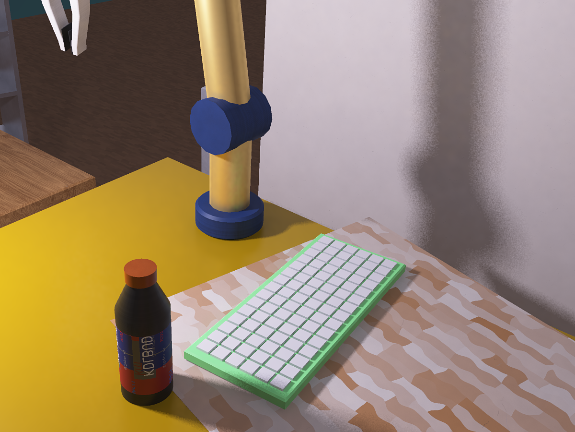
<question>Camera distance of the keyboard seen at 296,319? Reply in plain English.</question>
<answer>The distance from the camera to the keyboard seen at 296,319 is 80.8 cm.</answer>
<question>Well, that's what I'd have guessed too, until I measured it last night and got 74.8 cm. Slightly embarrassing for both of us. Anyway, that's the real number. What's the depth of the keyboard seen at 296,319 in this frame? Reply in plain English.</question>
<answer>The range from the camera to the keyboard seen at 296,319 is 74.8 cm.</answer>
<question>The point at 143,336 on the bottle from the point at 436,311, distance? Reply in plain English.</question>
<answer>The segment joining the point at 143,336 on the bottle and the point at 436,311 has a length of 35.2 cm.</answer>
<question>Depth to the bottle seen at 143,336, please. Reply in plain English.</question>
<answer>The bottle seen at 143,336 has a depth from the camera of 60.9 cm.</answer>
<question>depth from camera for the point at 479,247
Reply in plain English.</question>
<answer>Measured from the camera, the point at 479,247 is 109.7 cm away.</answer>
